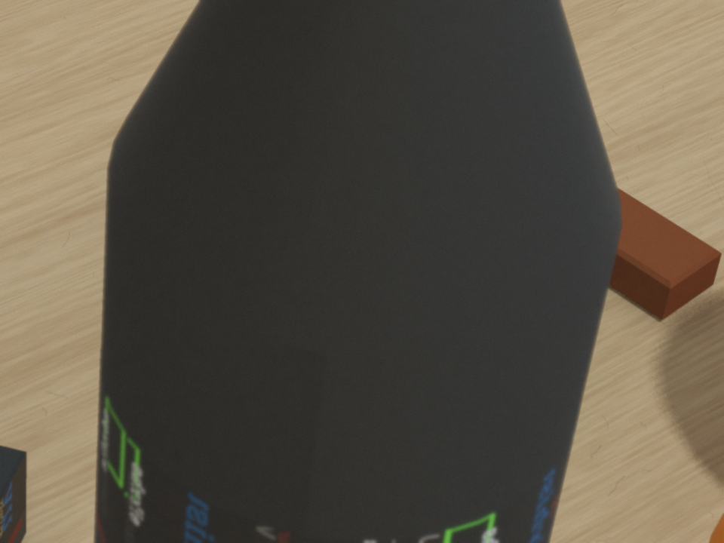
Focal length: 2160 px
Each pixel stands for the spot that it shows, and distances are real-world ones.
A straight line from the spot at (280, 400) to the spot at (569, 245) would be 45 mm long.
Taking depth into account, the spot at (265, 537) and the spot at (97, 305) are 264 mm apart.
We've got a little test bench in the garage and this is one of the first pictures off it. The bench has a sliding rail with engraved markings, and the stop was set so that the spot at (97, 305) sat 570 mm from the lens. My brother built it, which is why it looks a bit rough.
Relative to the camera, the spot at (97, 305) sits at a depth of 570 mm.
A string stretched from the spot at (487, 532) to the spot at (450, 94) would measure 75 mm.
